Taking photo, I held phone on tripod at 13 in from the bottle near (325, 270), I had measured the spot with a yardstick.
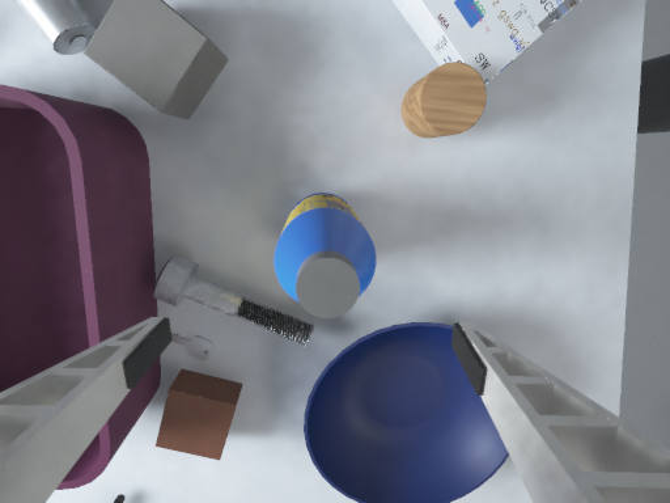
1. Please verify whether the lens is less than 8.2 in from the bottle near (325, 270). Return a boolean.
False
